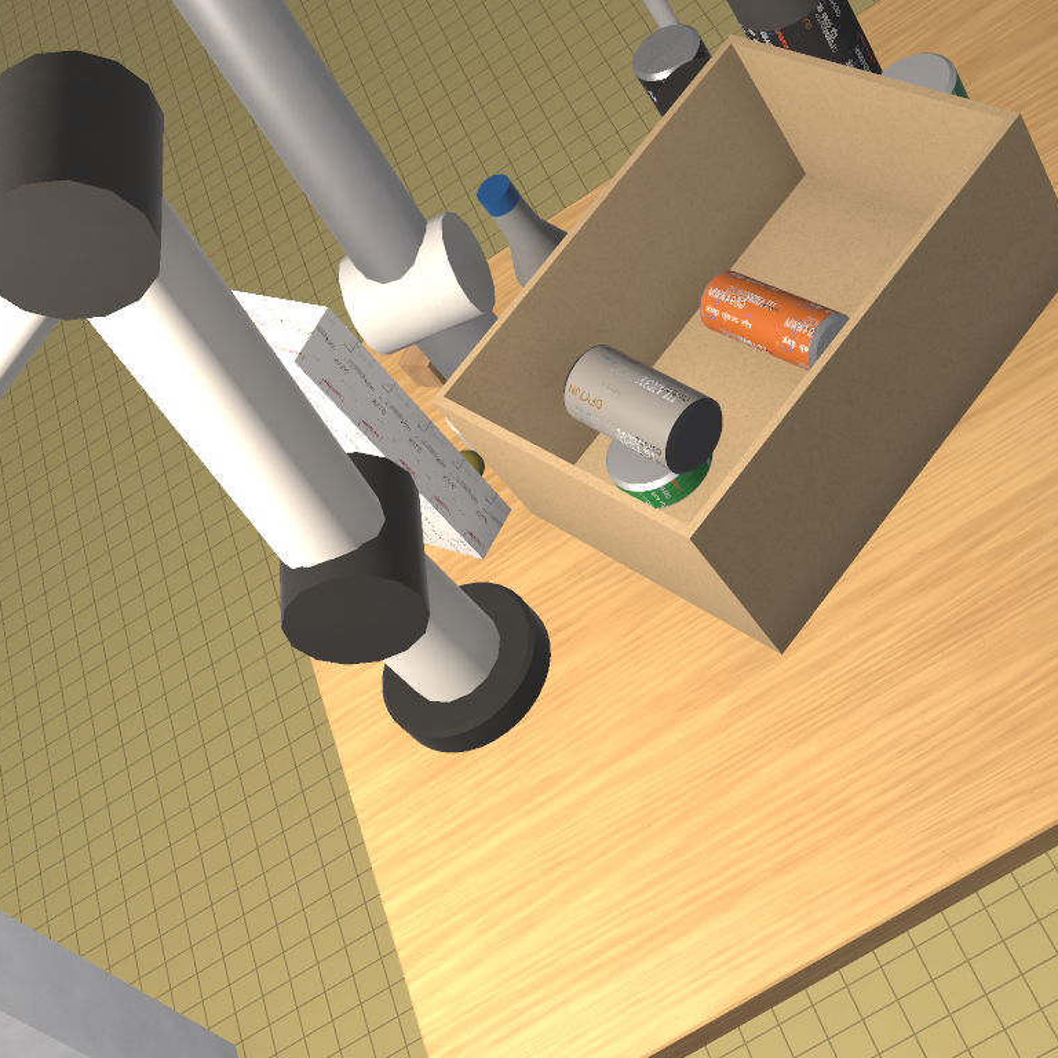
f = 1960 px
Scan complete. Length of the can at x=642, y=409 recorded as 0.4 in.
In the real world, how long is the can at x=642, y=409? That 0.4 in doesn't fit this picture. I'd estimate 0.4 feet.
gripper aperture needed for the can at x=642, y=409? My estimate is 0.2 feet.
